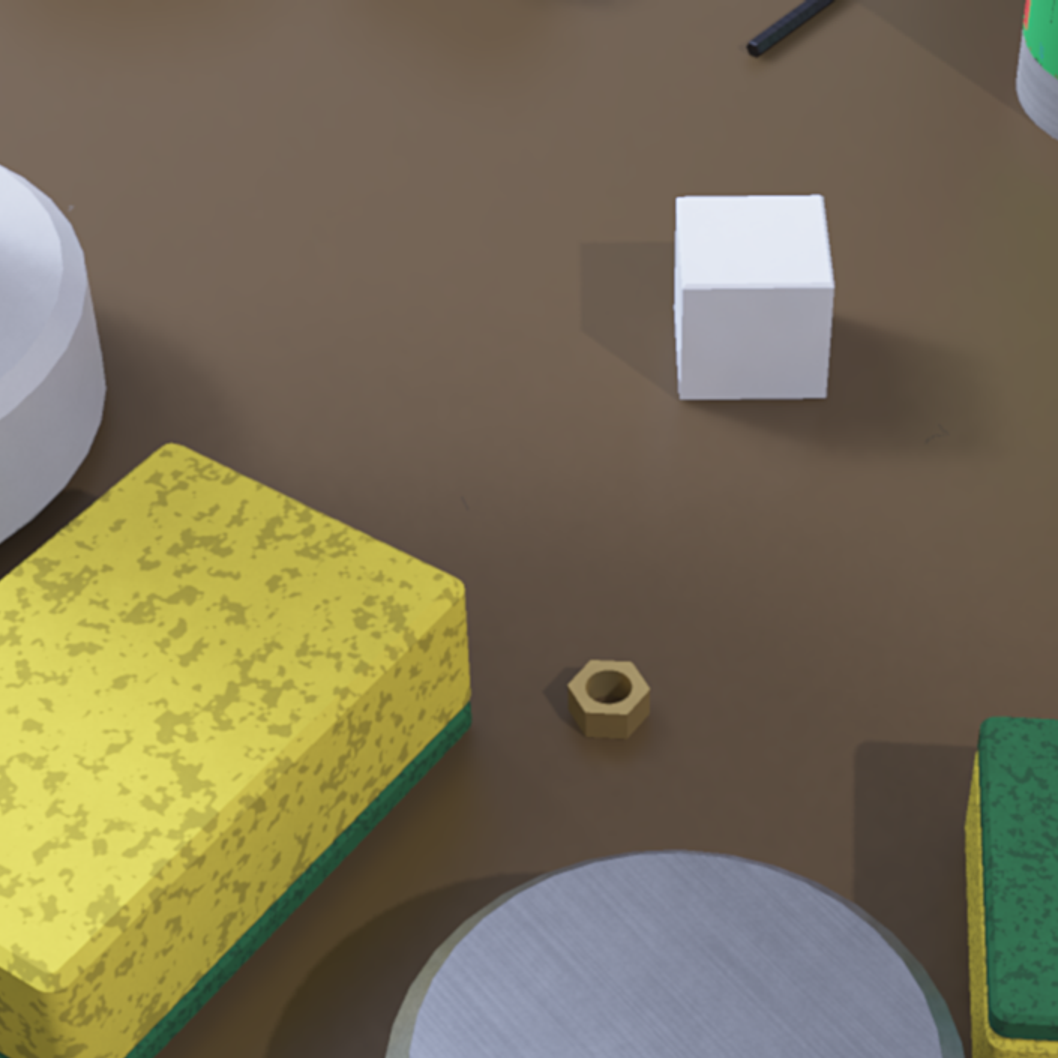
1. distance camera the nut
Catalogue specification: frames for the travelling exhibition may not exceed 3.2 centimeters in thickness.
46.8 centimeters
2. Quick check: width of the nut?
1.4 centimeters
